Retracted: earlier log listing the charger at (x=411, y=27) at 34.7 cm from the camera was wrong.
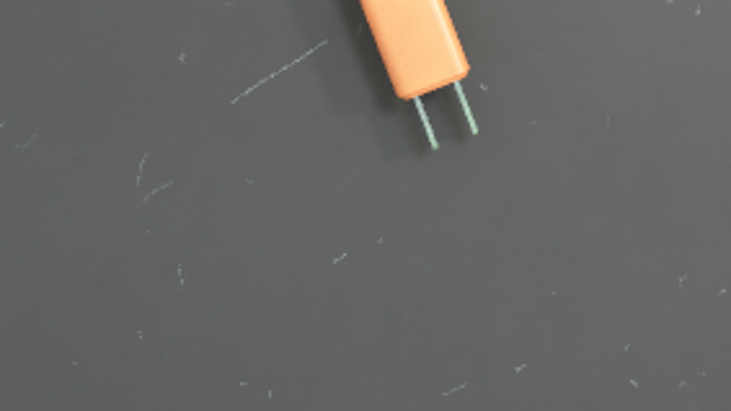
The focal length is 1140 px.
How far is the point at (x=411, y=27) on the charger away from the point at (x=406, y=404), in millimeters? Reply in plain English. The 3D distance between the point at (x=411, y=27) on the charger and the point at (x=406, y=404) comes to 123 mm.
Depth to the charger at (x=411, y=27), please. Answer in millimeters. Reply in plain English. Along the camera's viewing axis, the charger at (x=411, y=27) is 328 mm out.
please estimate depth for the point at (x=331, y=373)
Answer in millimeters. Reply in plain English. The depth of the point at (x=331, y=373) is 371 mm.
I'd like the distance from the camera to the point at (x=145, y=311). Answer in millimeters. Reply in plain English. Measured from the camera, the point at (x=145, y=311) is 368 mm away.
